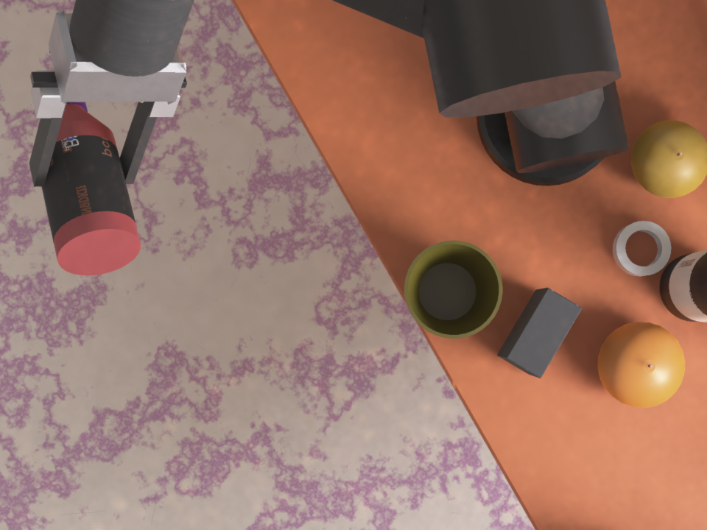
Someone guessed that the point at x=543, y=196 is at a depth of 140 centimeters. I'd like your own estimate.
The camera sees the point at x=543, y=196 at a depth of 122 centimeters.
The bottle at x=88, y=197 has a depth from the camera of 97 centimeters.
